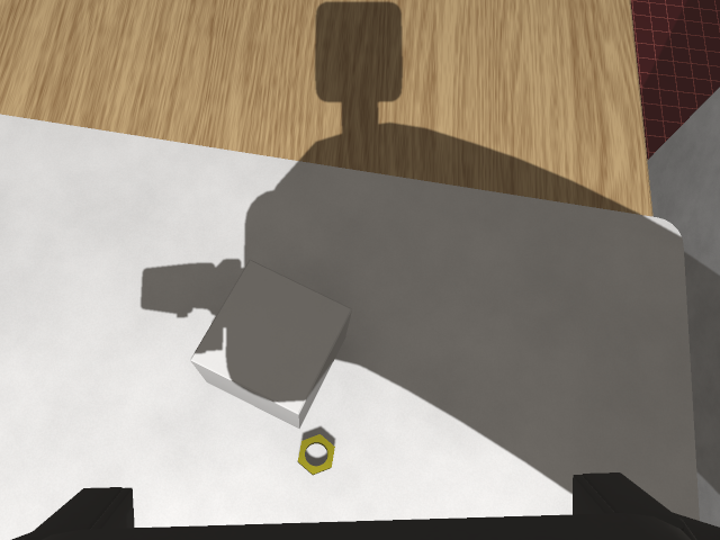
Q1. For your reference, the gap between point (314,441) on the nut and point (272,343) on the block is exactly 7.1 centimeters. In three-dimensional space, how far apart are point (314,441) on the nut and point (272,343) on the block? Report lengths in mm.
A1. 71

